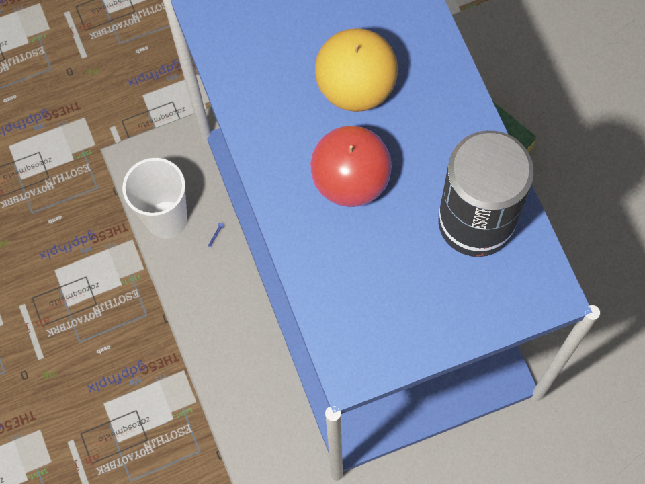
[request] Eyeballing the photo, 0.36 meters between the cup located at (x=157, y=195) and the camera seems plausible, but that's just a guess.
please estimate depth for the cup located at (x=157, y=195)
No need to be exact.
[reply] Approx. 1.41 meters.
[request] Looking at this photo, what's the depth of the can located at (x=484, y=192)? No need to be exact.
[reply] Approx. 0.95 meters.
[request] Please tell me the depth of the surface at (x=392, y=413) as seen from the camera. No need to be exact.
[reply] Approx. 1.33 meters.
